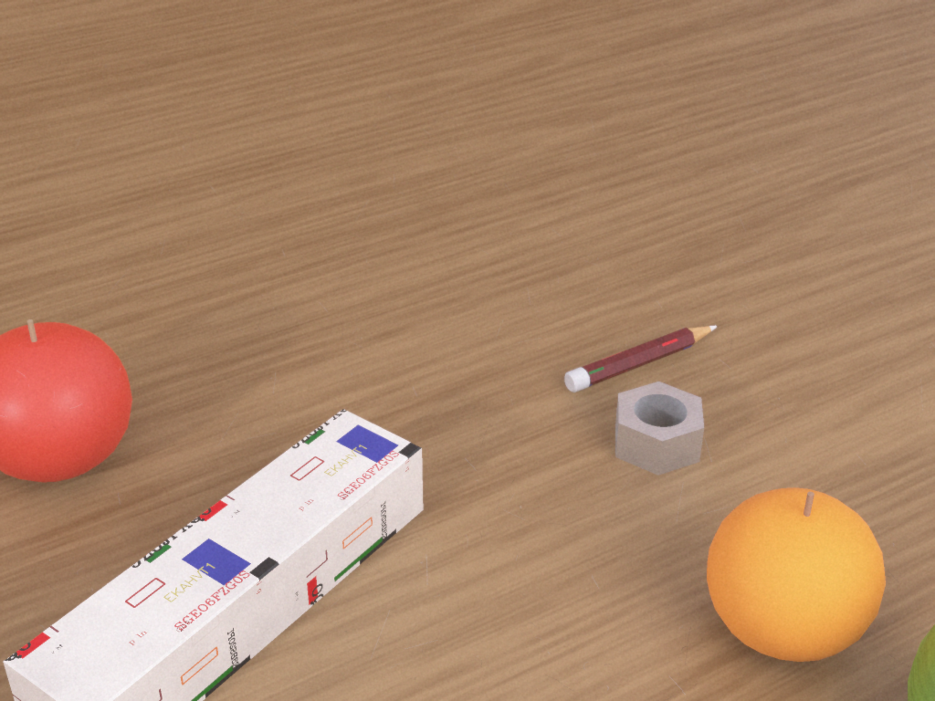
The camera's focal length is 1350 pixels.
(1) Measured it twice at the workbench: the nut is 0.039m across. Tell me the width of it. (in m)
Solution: 0.039m
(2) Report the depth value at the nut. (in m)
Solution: 0.601m
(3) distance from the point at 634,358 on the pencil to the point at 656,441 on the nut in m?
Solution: 0.078m
